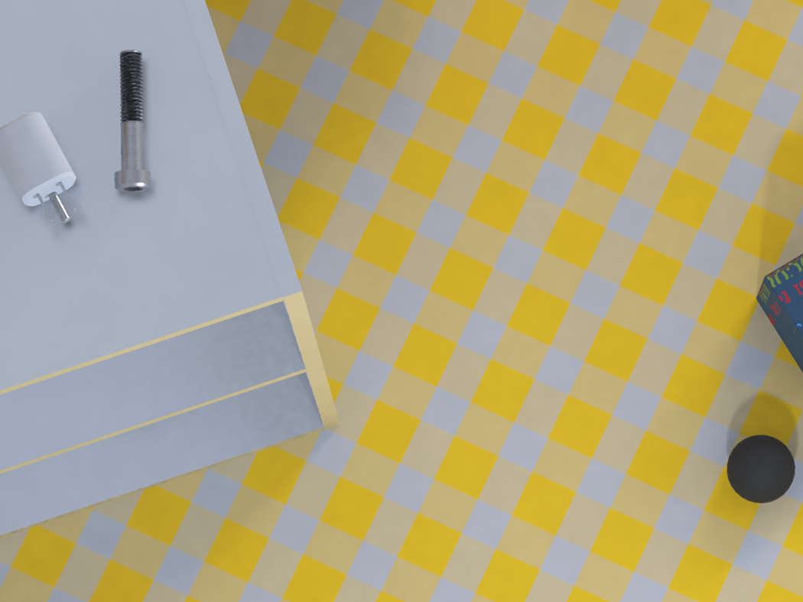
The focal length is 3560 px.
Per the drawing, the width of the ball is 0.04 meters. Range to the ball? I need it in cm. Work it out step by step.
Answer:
Actual size = 4.0 cm, as given
Edges: (730, 453), (791, 484)
Size in pixels = √((791 - 730)² + (484 - 453)²) = 68 px
Distance = focal length × actual size / size in pixels = 3560 × 4.0 / 68 = 209.4 cm
